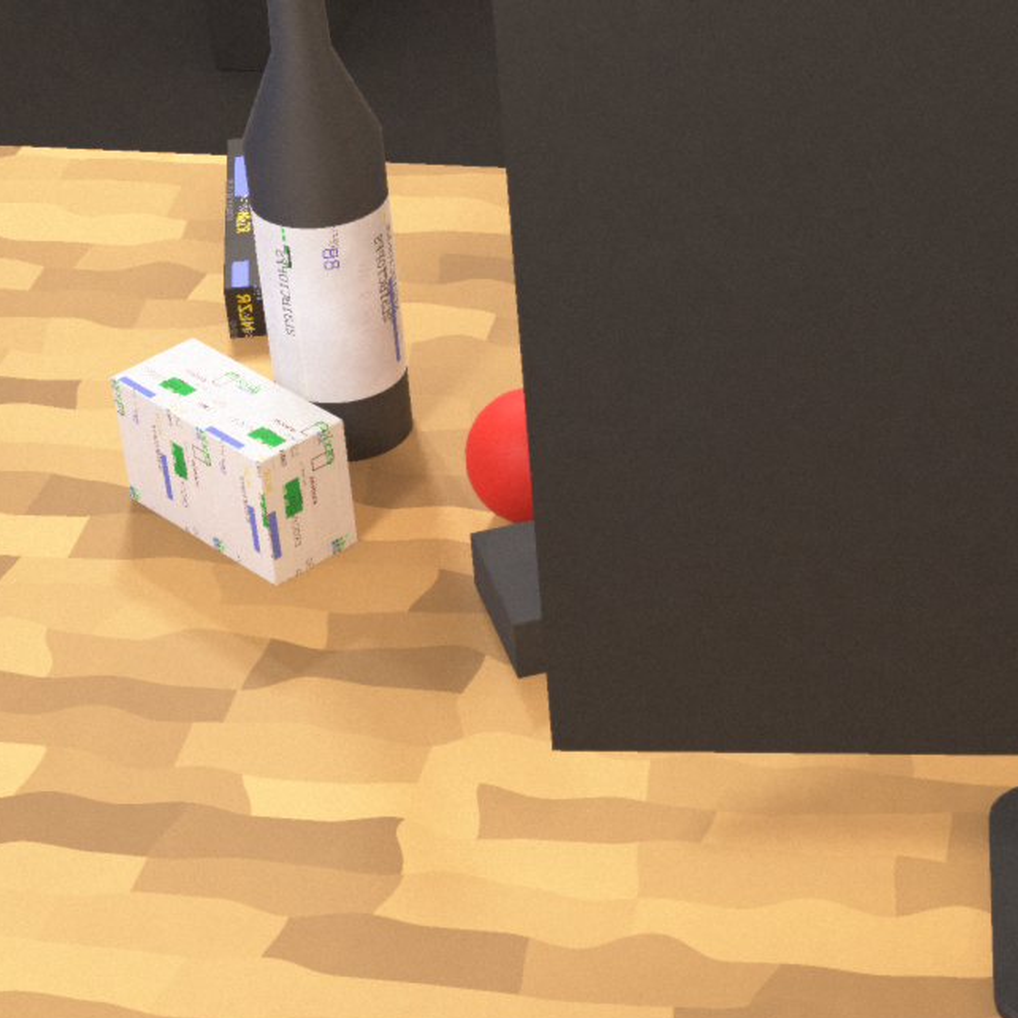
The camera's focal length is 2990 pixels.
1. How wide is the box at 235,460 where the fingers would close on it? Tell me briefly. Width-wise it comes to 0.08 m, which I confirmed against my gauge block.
0.08 m
